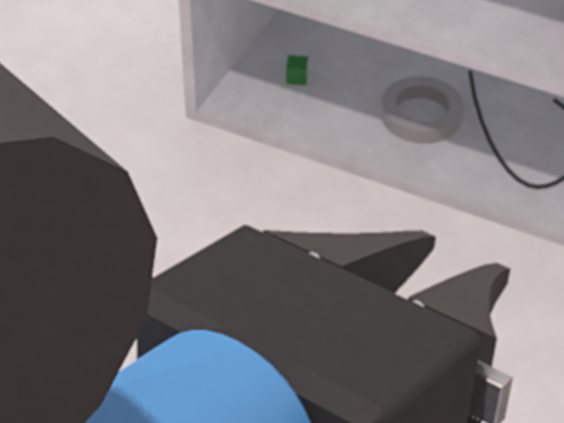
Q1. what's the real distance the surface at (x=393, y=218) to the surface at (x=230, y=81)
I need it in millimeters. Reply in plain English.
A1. The vector from the surface at (x=393, y=218) to the surface at (x=230, y=81) has a length of 338 millimeters.

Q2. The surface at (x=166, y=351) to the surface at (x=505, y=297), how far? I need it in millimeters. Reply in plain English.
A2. Between the surface at (x=166, y=351) and the surface at (x=505, y=297), the distance is 1340 millimeters.

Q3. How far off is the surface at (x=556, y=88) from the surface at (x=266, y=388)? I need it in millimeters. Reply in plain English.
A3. Taking depth into account, the surface at (x=266, y=388) and the surface at (x=556, y=88) are 1265 millimeters apart.

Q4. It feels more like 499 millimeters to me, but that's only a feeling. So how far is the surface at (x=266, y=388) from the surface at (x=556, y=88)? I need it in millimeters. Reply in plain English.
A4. Going straight from the surface at (x=266, y=388) to the surface at (x=556, y=88) covers 1265 millimeters.

